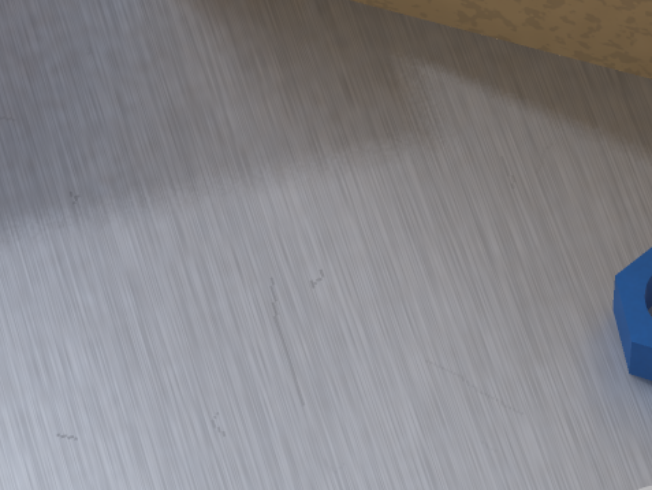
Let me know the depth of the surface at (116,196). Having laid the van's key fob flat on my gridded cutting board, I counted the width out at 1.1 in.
Approx. 21.3 in.
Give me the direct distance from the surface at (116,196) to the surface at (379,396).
Approx. 2.1 in.
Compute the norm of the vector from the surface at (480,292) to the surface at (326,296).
Approx. 0.9 in.
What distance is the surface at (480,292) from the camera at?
Approx. 20.9 in.
